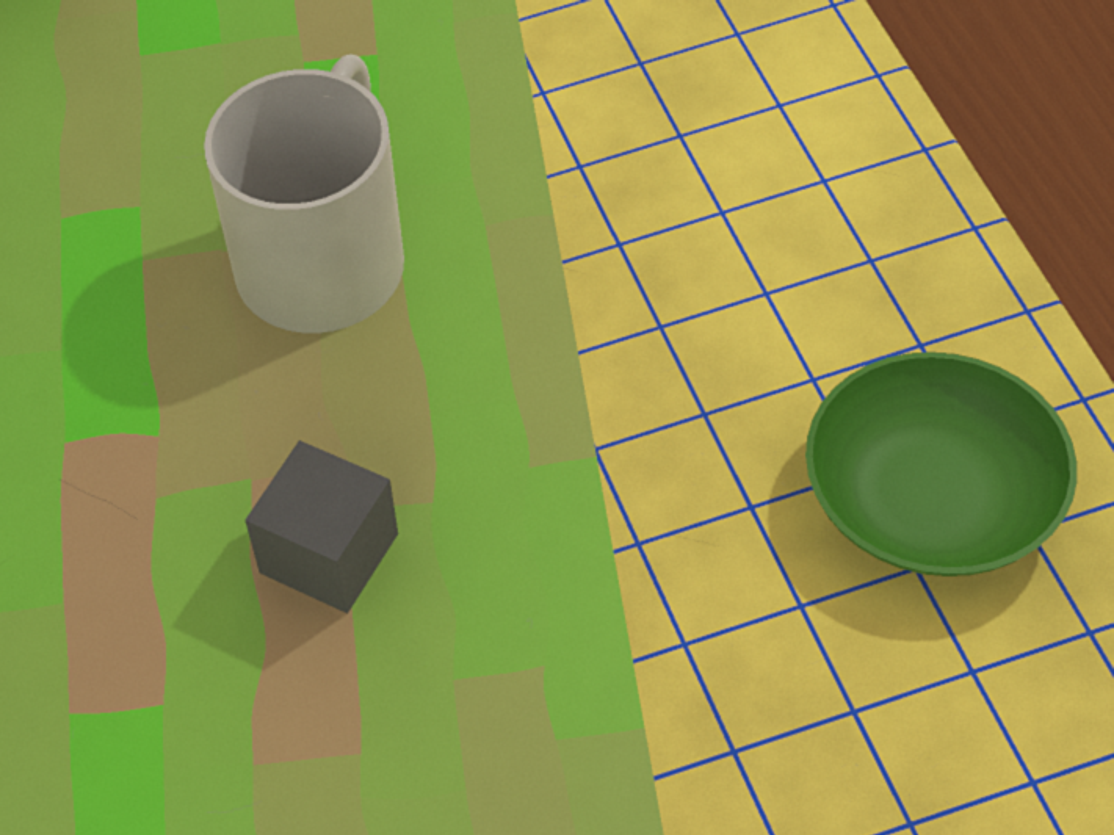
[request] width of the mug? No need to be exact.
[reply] 8cm.
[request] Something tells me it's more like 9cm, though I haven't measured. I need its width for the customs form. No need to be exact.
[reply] 8cm.
